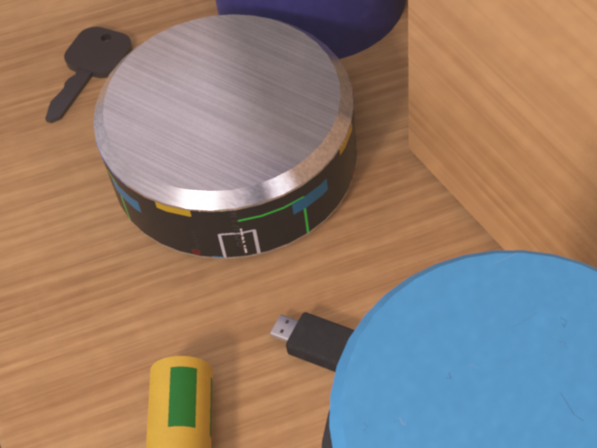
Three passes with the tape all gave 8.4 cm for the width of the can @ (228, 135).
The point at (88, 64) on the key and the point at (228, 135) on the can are 9.7 cm apart.
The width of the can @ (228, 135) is 8.4 cm.
